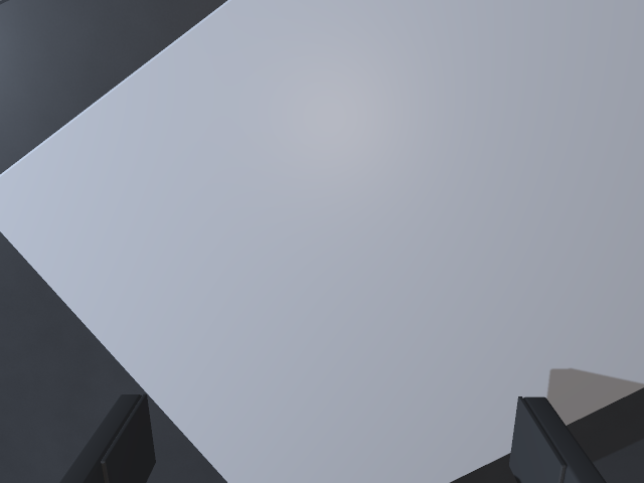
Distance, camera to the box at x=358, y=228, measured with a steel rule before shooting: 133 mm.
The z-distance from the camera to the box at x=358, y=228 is 133 mm.
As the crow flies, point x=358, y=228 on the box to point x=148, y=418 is 71 mm.
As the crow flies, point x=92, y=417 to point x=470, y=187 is 173 mm.
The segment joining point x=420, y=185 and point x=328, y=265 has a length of 34 mm.
